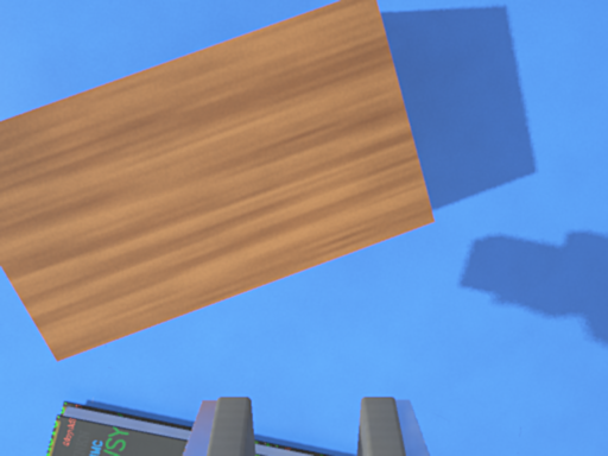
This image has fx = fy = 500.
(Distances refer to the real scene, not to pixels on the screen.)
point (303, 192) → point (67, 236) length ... 6.2 centimeters
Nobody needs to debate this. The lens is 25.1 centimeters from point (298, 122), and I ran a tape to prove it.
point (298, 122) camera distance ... 25.1 centimeters
